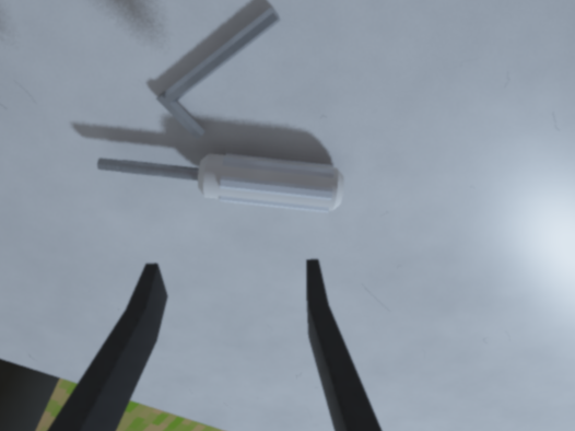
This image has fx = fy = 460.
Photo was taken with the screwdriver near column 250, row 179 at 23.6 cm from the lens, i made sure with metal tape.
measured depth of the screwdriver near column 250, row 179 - 23.6 cm
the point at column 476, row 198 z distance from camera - 26.6 cm
